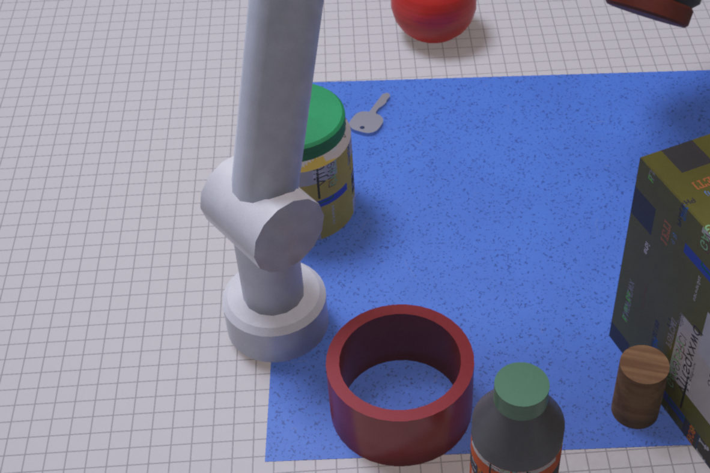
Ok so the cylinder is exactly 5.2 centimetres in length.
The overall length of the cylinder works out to 5.2 centimetres.
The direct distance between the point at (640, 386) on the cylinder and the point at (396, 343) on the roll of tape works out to 15.2 centimetres.
